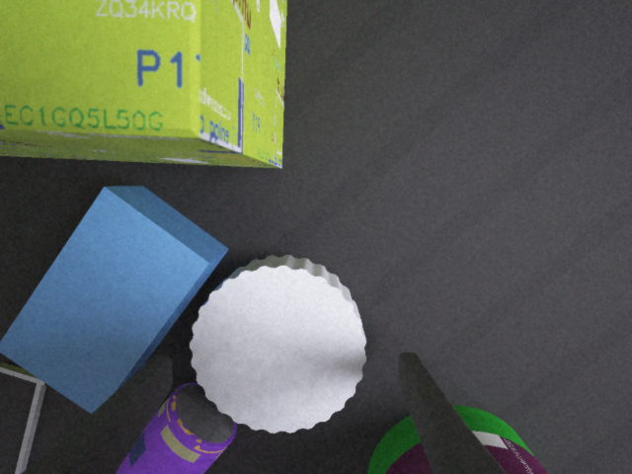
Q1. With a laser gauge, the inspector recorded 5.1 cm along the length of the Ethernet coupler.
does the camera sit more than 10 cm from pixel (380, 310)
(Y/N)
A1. Y

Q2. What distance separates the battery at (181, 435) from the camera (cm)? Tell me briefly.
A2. The camera is 11.6 cm from the battery at (181, 435).

